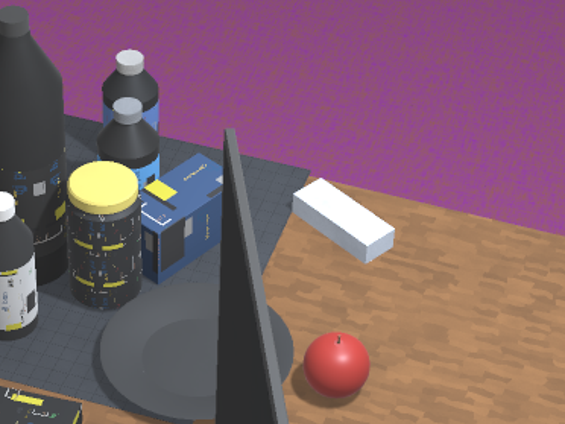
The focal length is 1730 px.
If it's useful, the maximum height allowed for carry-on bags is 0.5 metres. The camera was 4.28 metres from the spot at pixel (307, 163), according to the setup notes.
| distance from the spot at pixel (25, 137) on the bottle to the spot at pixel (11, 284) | 0.19 metres |
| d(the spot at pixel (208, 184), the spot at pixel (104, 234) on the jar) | 0.21 metres |
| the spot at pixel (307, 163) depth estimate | 4.28 metres |
